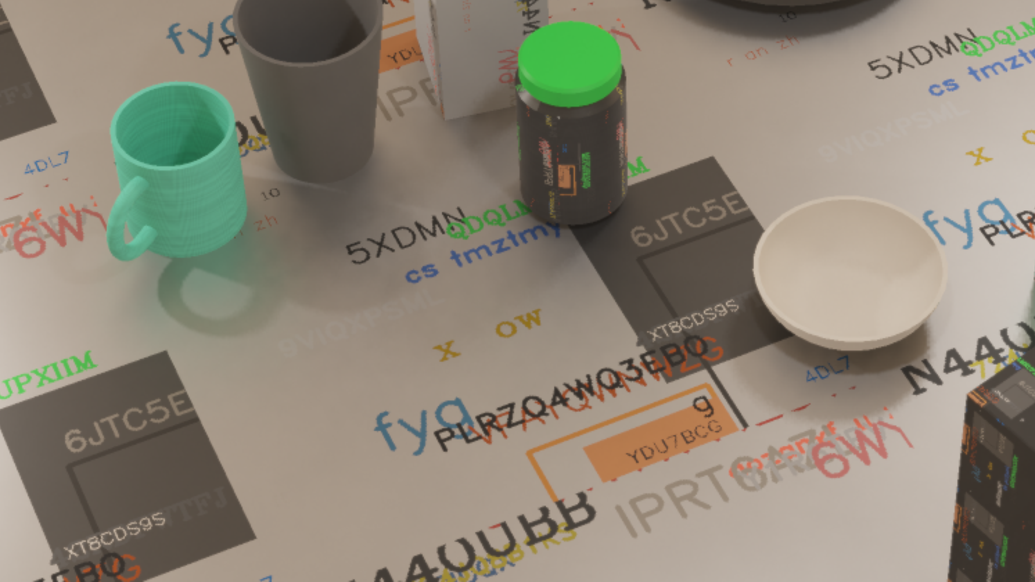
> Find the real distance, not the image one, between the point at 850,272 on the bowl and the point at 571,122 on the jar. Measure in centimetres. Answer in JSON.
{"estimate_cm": 19}
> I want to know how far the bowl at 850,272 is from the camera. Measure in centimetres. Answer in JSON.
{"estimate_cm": 181}
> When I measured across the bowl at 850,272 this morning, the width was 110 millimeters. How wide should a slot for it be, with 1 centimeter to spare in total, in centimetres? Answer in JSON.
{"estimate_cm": 12}
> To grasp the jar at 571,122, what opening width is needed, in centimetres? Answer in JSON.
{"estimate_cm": 6}
